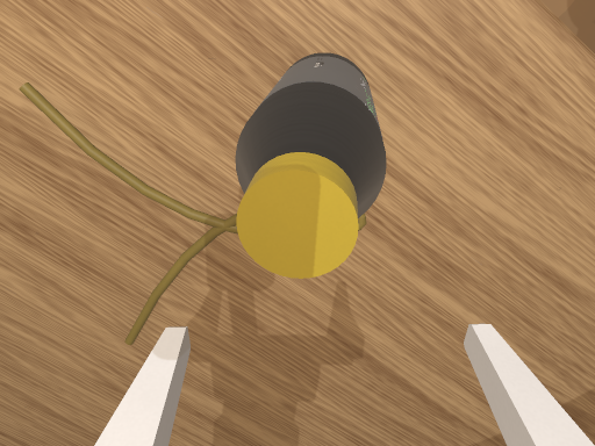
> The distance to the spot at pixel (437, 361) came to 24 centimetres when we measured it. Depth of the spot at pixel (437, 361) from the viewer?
24 centimetres
